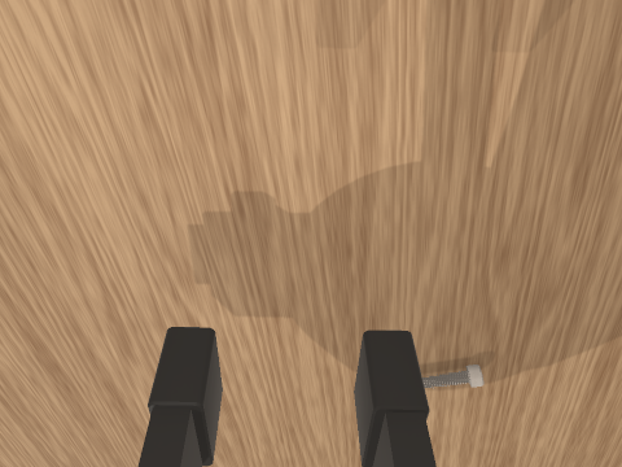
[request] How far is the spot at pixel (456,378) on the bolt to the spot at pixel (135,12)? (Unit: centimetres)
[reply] 18.8
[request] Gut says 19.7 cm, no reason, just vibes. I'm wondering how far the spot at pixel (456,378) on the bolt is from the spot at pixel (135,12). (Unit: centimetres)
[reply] 18.8
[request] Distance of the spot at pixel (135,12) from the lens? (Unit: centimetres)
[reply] 13.3
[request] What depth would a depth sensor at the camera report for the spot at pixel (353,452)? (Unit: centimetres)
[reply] 26.7
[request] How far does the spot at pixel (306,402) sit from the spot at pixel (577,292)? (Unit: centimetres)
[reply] 12.8
